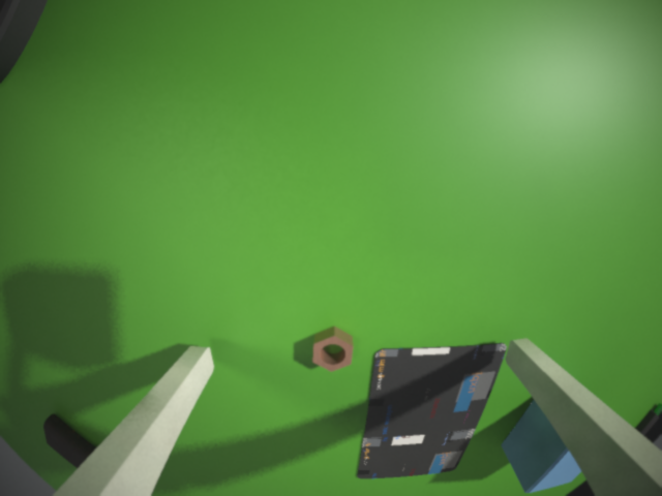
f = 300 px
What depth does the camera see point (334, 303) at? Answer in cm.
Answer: 9.8 cm
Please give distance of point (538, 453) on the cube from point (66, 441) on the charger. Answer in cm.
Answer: 27.2 cm
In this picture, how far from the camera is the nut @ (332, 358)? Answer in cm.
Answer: 10.1 cm
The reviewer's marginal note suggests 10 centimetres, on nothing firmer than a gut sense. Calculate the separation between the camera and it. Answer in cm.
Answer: 10.1 cm
